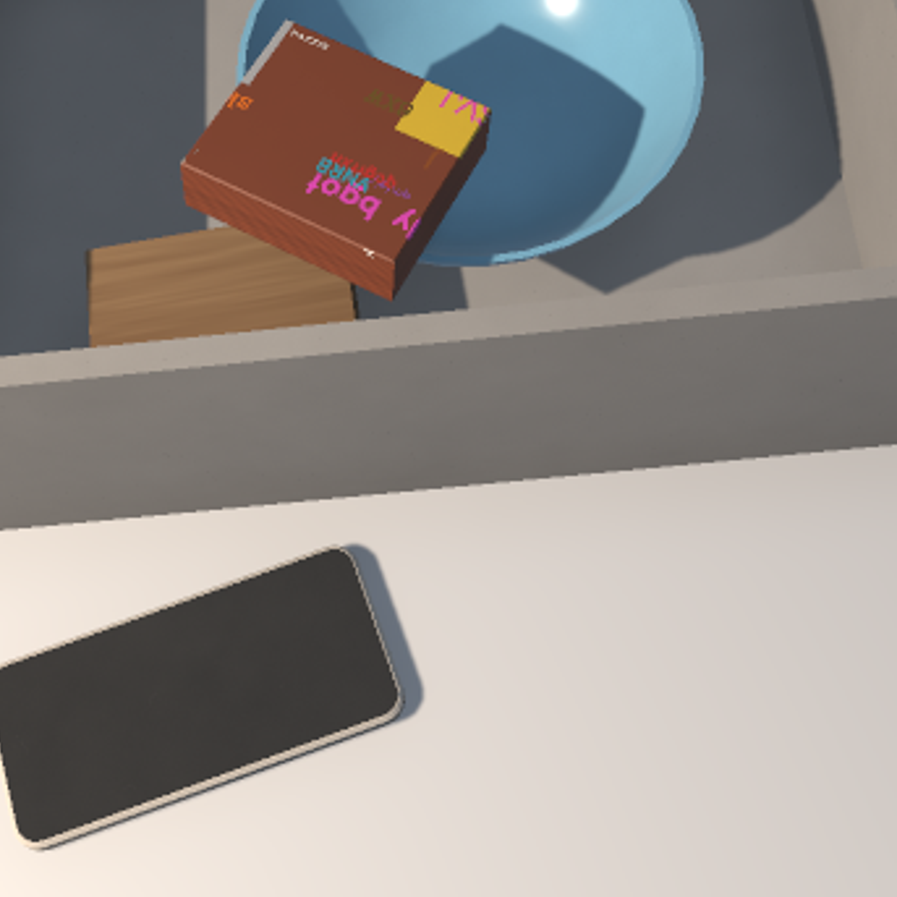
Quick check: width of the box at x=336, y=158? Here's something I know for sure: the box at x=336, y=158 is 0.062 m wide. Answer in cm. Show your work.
True size ≈ 6.2 cm (from the question)
No estimate is needed, so the answer is 6.2 cm.
